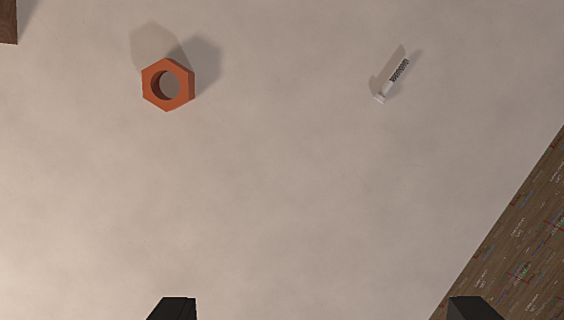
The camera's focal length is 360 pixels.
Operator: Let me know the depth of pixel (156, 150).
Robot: 33.8 centimeters
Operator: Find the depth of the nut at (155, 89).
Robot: 31.2 centimeters
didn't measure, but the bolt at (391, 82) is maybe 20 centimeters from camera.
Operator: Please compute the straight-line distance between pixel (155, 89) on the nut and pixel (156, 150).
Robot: 5.8 centimeters
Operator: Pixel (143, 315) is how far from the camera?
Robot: 38 centimeters
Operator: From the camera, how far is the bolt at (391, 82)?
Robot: 30.7 centimeters
